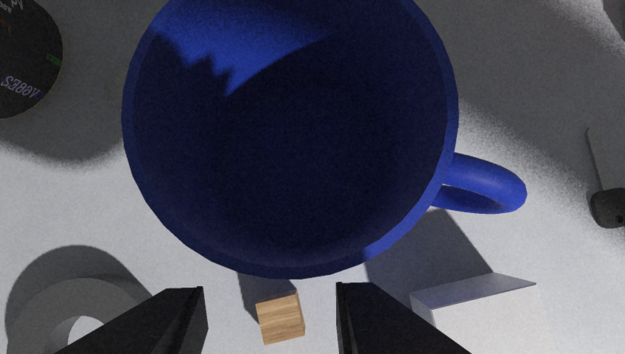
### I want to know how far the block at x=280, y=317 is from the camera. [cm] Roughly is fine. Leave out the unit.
20

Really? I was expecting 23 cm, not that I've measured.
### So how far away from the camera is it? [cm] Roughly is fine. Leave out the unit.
20

